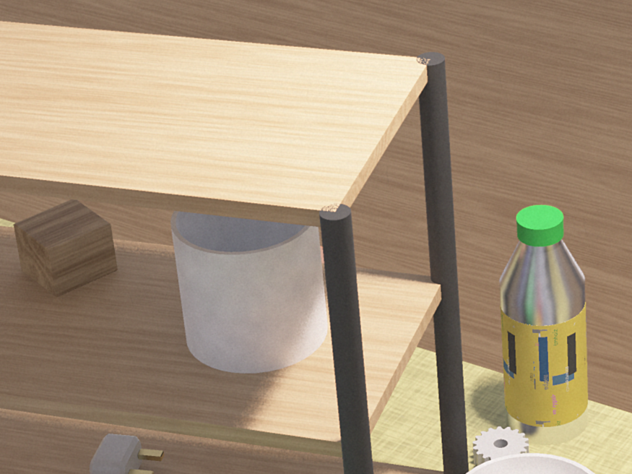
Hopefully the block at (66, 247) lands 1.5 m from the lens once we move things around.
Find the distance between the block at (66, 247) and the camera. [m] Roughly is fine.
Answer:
1.4 m
